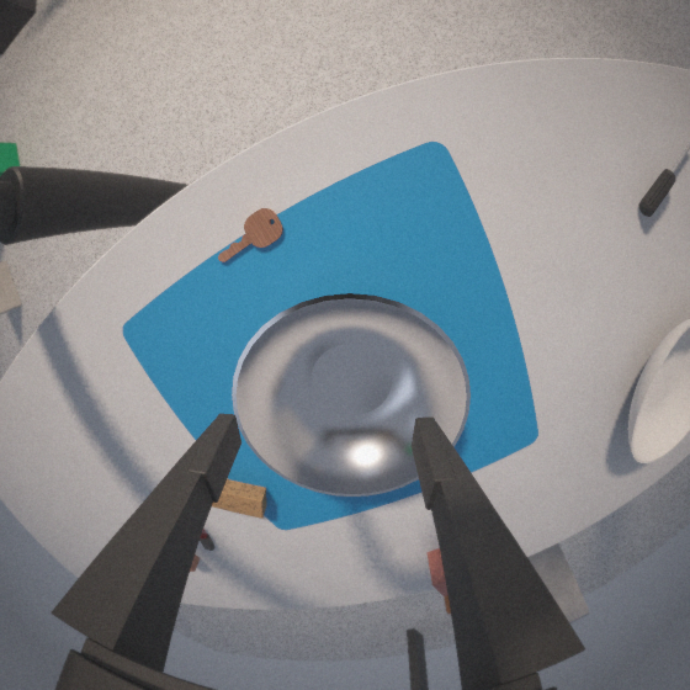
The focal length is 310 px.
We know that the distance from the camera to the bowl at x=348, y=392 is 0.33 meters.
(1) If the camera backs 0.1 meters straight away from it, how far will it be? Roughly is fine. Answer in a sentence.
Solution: That comes to 0.43 meters.
